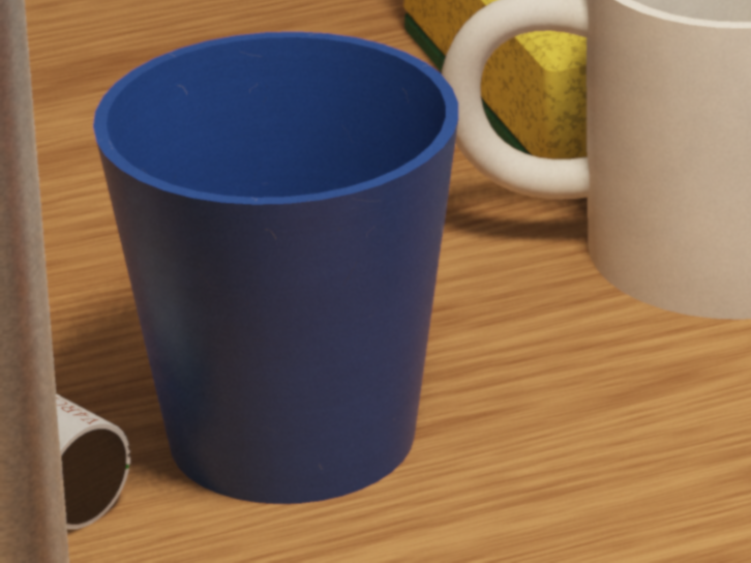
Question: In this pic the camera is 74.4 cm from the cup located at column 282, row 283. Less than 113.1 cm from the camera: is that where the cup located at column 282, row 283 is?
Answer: Yep

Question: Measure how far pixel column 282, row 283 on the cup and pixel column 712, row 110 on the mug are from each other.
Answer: 11 cm

